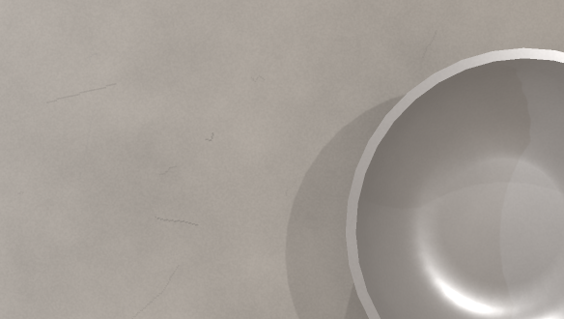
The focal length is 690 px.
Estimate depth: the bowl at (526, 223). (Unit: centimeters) 22.2 centimeters
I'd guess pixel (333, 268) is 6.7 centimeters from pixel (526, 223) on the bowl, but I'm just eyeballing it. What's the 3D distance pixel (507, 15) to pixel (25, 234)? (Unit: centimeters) 17.6 centimeters
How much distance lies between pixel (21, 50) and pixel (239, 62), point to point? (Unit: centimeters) 7.2 centimeters
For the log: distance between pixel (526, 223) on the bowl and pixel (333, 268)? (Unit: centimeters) 6.5 centimeters
